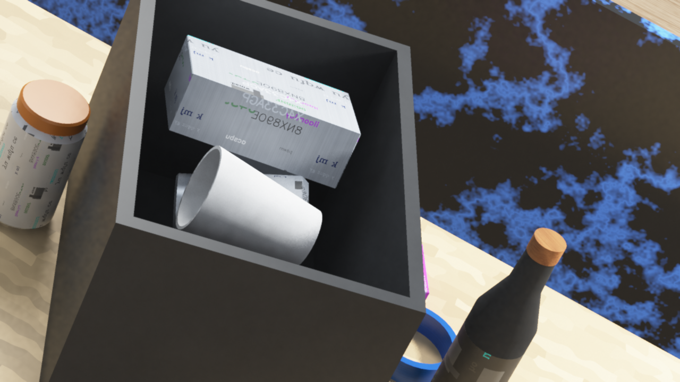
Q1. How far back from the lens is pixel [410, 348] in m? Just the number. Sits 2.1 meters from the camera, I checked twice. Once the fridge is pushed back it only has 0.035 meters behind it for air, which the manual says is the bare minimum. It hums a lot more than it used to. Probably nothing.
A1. 2.1

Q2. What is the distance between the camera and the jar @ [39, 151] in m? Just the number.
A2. 2

